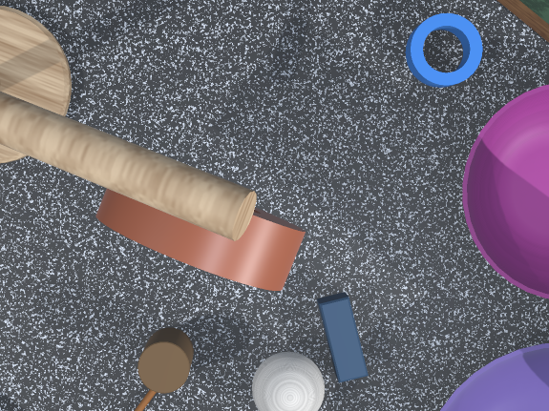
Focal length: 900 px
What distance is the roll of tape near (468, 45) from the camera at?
0.616 metres

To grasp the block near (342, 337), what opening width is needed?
0.021 metres

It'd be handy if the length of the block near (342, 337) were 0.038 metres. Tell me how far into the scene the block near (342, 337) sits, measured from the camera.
0.611 metres

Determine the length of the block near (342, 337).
0.058 metres

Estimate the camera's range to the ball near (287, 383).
0.589 metres

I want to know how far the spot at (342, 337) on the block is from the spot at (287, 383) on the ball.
0.051 metres

